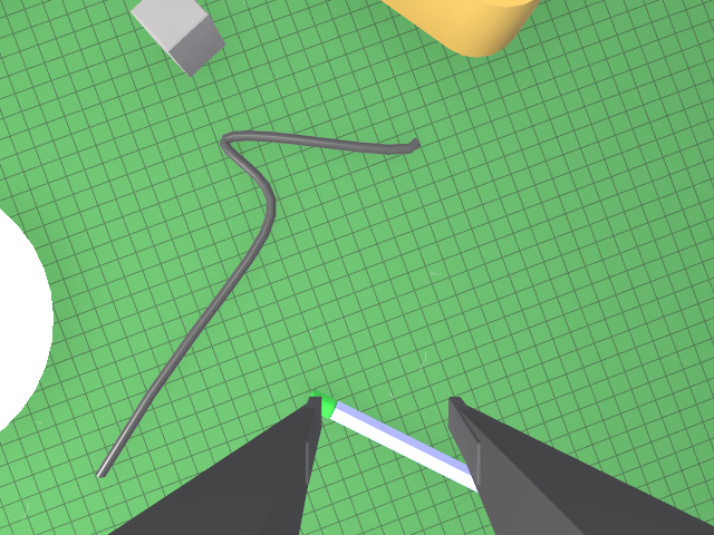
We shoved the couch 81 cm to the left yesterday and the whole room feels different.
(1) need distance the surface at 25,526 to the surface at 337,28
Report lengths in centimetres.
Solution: 31.9 cm
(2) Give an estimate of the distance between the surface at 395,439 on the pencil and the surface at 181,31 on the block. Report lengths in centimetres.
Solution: 22.9 cm
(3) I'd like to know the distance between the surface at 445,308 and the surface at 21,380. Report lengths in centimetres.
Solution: 22 cm
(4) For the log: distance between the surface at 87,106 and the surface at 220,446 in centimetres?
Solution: 19.9 cm
